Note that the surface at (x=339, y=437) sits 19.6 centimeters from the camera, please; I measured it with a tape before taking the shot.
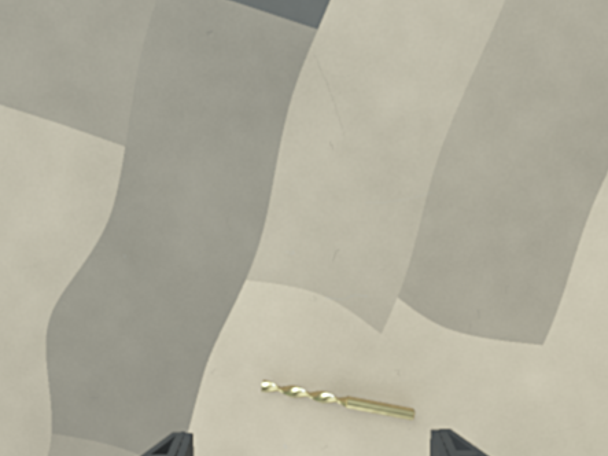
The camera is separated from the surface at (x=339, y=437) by 19.6 centimeters.
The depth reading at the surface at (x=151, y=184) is 17.6 centimeters.
